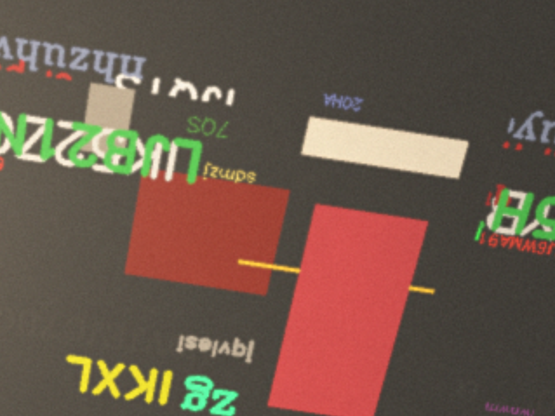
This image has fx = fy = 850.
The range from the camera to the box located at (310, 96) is 188 mm.
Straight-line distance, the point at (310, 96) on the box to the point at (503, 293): 66 mm.
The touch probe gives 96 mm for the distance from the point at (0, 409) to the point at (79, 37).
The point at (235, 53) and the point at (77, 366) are 85 mm apart.
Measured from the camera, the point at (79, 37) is 178 mm away.
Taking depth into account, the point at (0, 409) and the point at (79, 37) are 96 mm apart.
